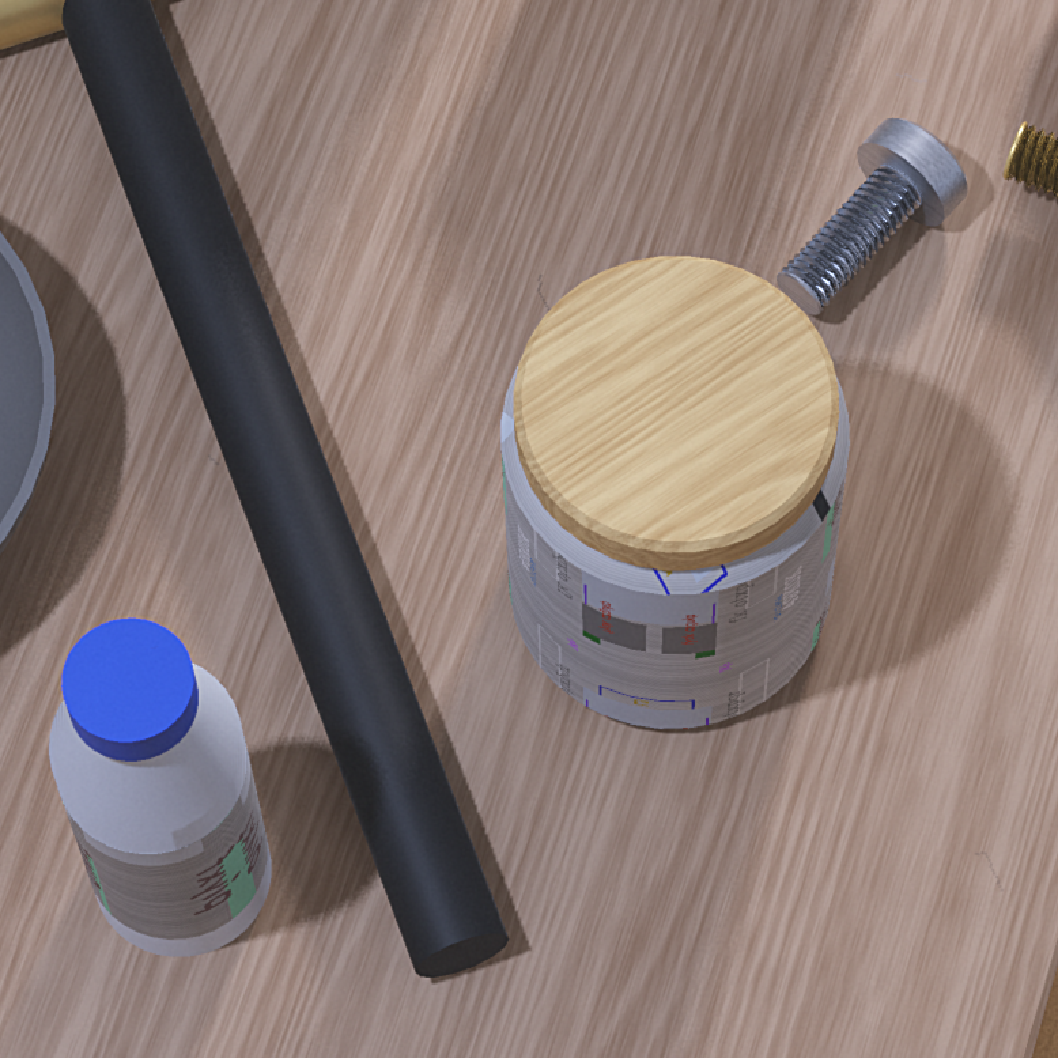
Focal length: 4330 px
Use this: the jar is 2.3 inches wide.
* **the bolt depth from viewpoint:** 32.7 inches
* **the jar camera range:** 28.8 inches
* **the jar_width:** 2.3 inches
